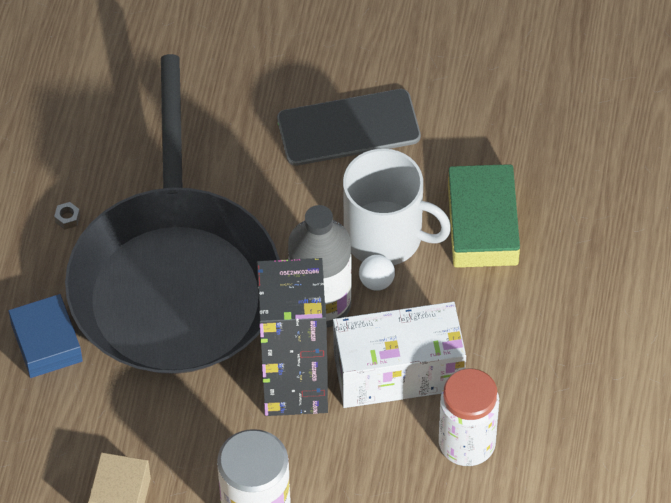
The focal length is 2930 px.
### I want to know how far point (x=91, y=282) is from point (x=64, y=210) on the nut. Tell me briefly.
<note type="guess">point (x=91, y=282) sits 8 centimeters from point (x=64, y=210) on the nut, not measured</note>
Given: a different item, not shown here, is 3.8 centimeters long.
My estimate is 10 centimeters.

